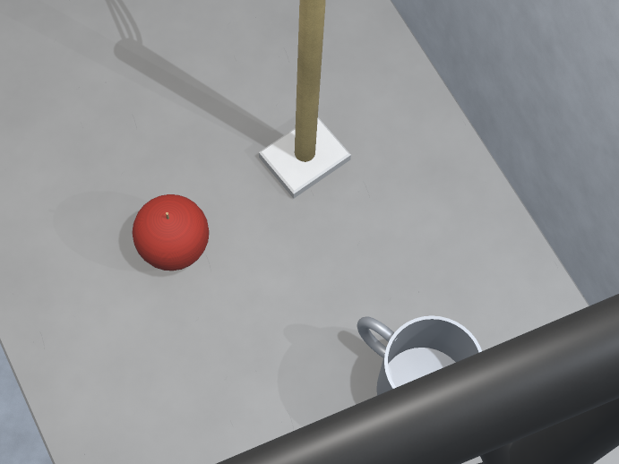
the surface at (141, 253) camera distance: 44.3 inches
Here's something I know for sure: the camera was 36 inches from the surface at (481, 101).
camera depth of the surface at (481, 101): 36 inches
